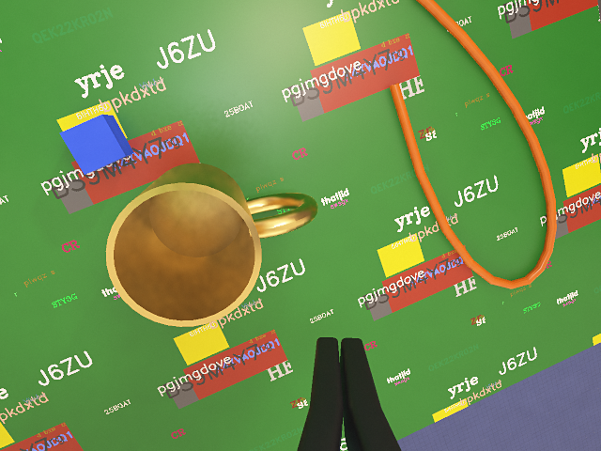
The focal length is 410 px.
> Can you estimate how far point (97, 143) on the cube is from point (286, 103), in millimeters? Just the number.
116
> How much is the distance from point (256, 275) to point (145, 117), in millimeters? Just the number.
135
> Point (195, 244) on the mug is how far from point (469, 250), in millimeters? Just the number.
206
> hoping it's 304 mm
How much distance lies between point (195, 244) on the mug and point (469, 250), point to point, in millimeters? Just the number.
206
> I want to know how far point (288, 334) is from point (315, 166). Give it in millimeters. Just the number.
126
